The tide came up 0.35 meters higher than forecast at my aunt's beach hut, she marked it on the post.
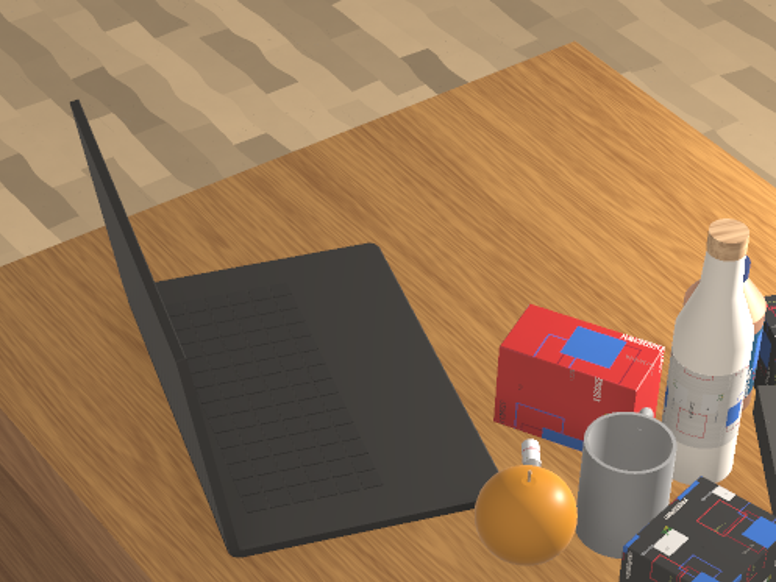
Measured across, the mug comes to 0.07 meters.
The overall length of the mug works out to 0.11 meters.
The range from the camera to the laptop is 2.04 meters.
